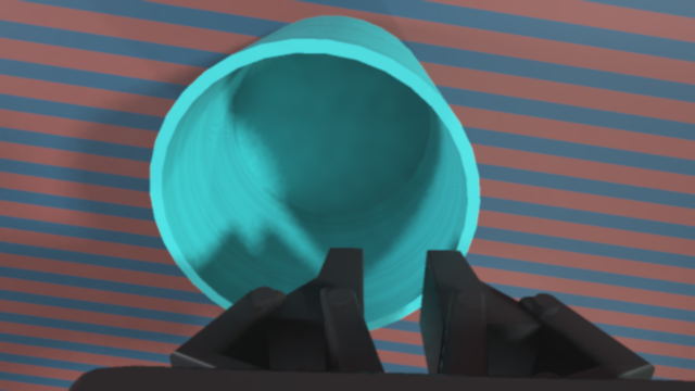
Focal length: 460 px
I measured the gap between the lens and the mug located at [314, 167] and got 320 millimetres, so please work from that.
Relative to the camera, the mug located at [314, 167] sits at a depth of 320 millimetres.
